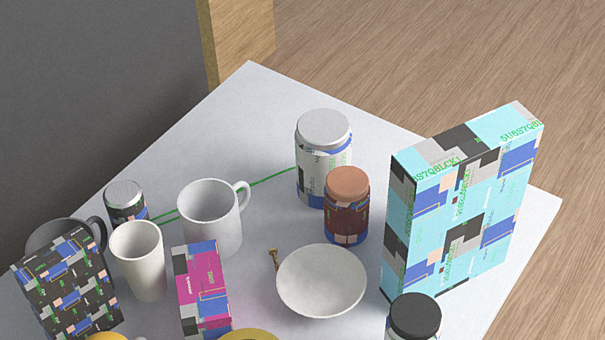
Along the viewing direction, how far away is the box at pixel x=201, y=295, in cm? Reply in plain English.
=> The box at pixel x=201, y=295 has a depth from the camera of 102.4 centimeters.
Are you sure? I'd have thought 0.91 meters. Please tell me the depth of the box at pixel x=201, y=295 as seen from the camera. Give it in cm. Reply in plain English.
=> The depth at the box at pixel x=201, y=295 is 102.4 centimeters.
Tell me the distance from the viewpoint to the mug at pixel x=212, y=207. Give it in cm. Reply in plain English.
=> In camera coordinates, the mug at pixel x=212, y=207 has a depth of 119.6 centimeters.
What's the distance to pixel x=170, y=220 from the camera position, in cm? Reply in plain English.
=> The camera sees pixel x=170, y=220 at a depth of 121.1 centimeters.
